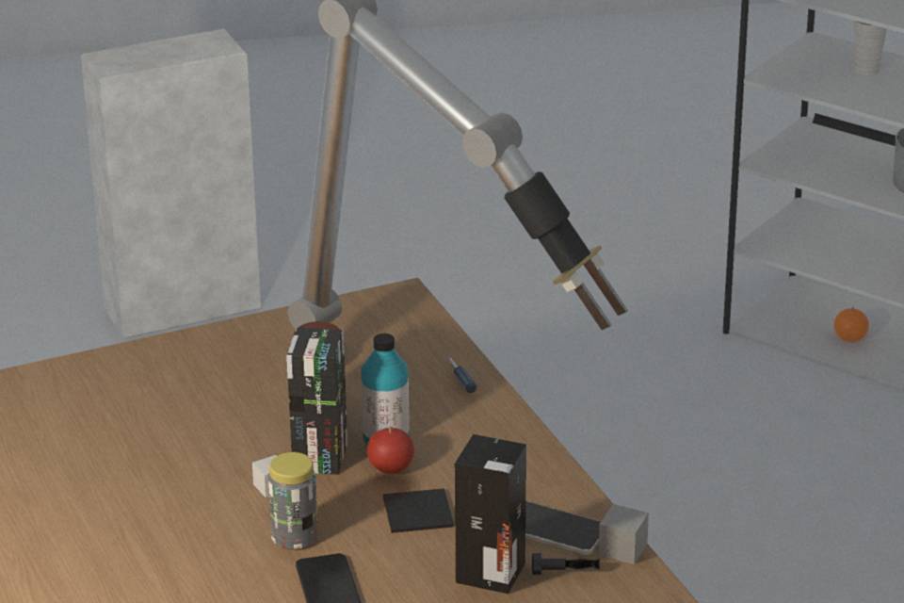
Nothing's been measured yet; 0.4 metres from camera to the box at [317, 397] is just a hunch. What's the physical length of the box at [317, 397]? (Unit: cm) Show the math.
Depth ≈ 338.2 cm
Endpoints: (314, 328), (319, 473)
Span in the image = √((319 - 314)² + (473 - 328)²) = 145 px
Focal length ≈ 2410 px
Actual span = depth · span in the image / focal length = 338.2 · 145 / 2410 = 20.3 cm
